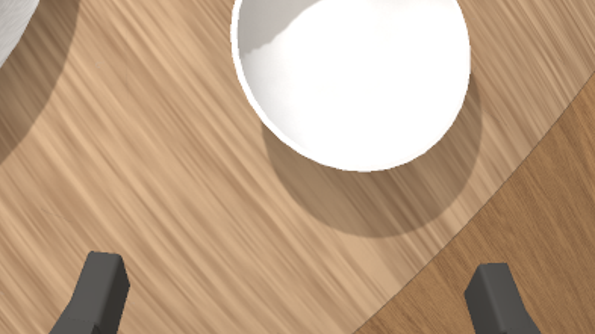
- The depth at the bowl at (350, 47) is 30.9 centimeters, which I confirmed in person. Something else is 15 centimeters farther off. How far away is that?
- 45.9 centimeters.
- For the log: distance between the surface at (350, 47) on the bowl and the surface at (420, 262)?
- ~15.9 centimeters.
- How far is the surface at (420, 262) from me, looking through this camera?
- ~32.8 centimeters.
